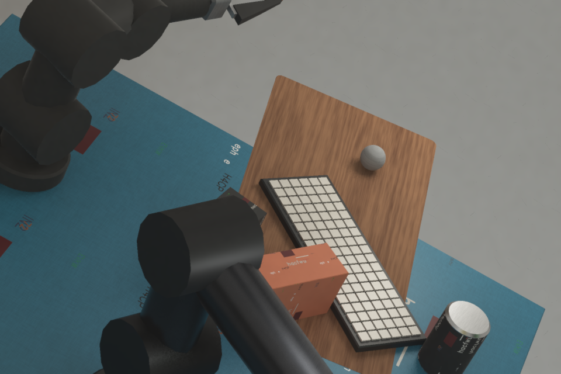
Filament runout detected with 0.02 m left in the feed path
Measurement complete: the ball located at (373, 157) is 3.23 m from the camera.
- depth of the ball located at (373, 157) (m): 3.23
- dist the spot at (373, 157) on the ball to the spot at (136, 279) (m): 0.55
